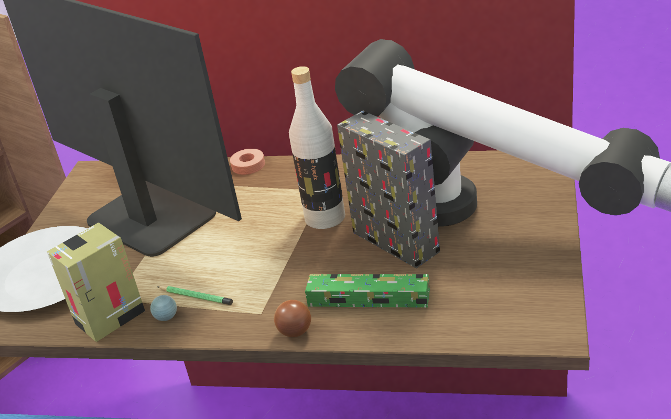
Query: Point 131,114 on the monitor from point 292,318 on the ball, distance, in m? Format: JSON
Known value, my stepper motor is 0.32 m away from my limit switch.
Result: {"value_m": 0.48}
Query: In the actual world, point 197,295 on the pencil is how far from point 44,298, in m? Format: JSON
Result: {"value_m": 0.28}
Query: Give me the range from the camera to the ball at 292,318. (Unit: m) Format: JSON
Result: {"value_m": 1.4}
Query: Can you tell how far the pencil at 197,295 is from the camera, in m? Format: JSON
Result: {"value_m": 1.54}
